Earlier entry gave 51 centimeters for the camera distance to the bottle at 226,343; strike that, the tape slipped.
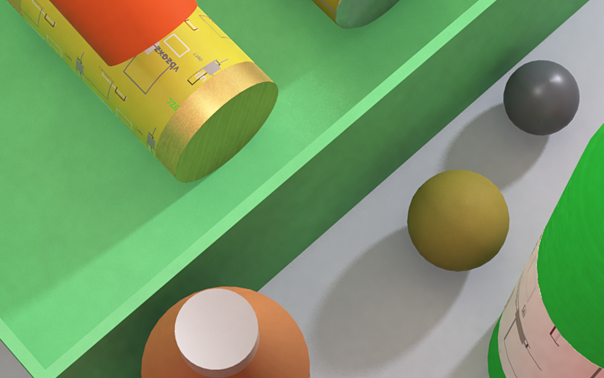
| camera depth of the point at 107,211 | 70.7 centimeters |
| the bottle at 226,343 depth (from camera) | 48.2 centimeters |
